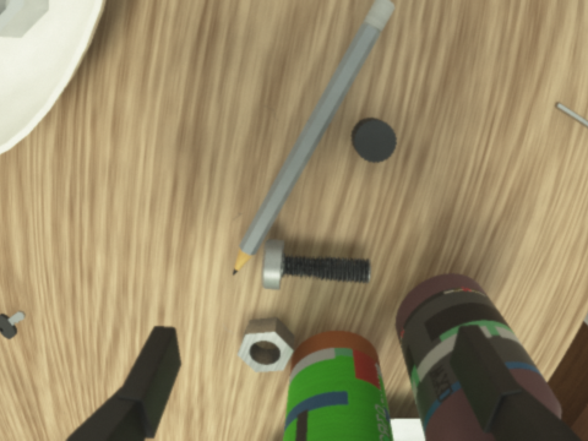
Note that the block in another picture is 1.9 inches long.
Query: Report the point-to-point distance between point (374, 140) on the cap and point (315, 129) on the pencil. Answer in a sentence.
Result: The 3D distance between point (374, 140) on the cap and point (315, 129) on the pencil comes to 1 inch.
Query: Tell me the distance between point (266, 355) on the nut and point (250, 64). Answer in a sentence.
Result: The 3D distance between point (266, 355) on the nut and point (250, 64) comes to 5.8 inches.
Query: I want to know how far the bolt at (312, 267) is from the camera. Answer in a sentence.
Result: The camera is separated from the bolt at (312, 267) by 6.7 inches.
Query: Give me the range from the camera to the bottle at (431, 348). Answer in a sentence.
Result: The bottle at (431, 348) has a depth from the camera of 5.8 inches.
